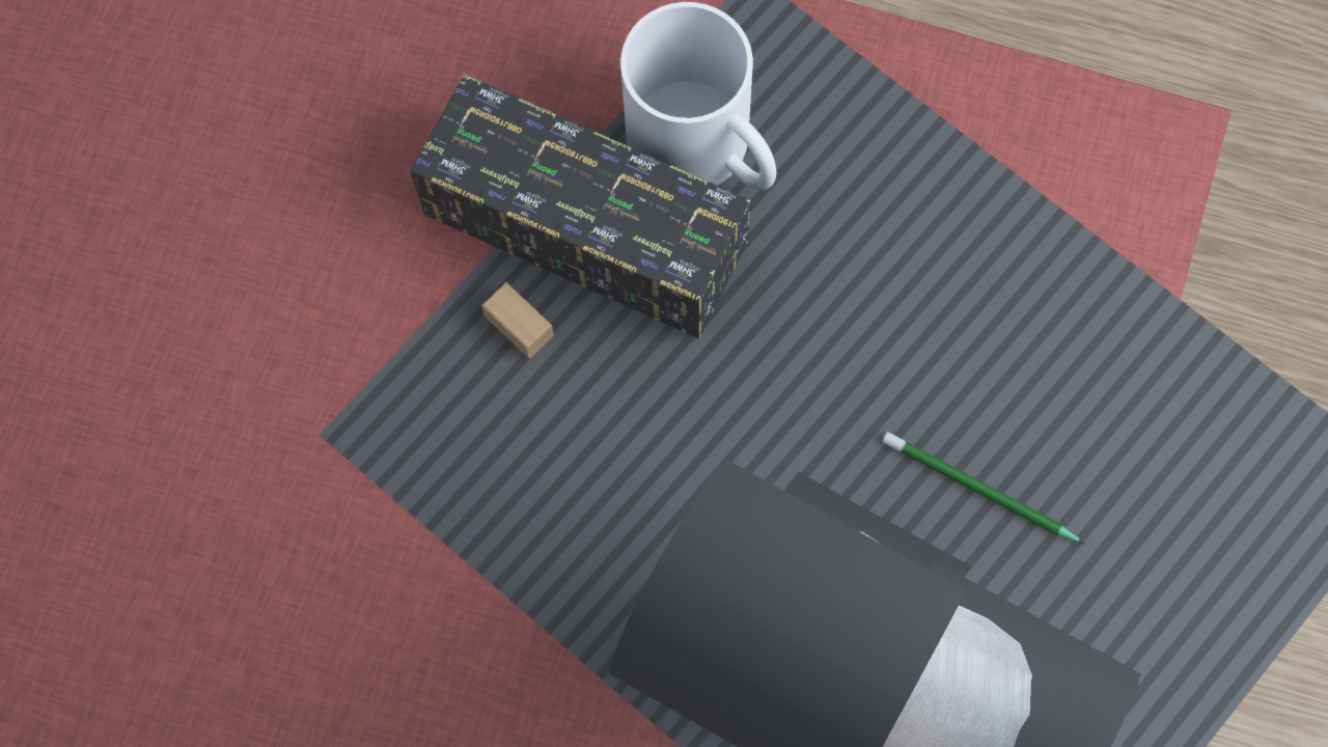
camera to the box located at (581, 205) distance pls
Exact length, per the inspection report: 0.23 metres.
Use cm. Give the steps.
Actual size = 23.0 cm (as stated)
Edges: (430, 136), (731, 272)
Apparent size = sqrt((731 - 430)^2 + (272 - 136)^2) = 330 px
Focal length: about 2200 px
Distance from the camera = focal length * actual size / apparent size = 2200 * 23.0 / 330 = 153.3 cm
